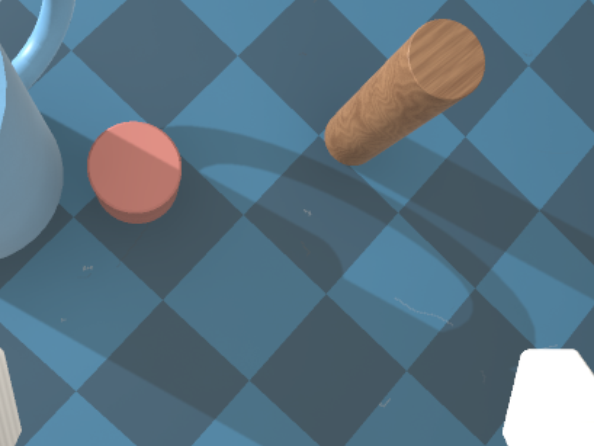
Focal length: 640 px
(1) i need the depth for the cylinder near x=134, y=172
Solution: I'd estimate 216 mm.
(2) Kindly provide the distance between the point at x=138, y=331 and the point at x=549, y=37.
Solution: They're about 221 mm apart.
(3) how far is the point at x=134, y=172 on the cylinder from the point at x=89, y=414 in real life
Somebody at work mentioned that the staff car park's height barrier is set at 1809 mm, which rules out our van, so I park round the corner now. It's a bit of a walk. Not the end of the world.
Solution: Somewhere around 92 mm.
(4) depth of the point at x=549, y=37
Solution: It's about 296 mm away.
